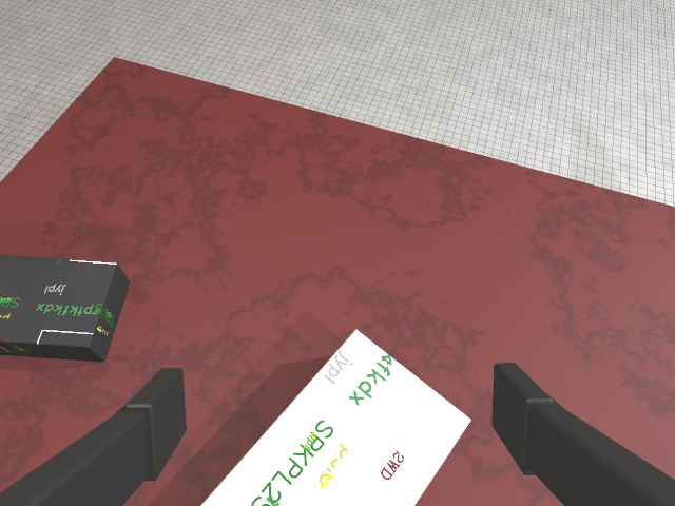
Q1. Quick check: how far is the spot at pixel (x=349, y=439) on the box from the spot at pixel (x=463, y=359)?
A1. Measured point to point, the spot at pixel (x=349, y=439) on the box and the spot at pixel (x=463, y=359) are 5.8 inches apart.

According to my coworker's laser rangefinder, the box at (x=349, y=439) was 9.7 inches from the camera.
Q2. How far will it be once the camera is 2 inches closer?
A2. It works out to 7.7 inches.

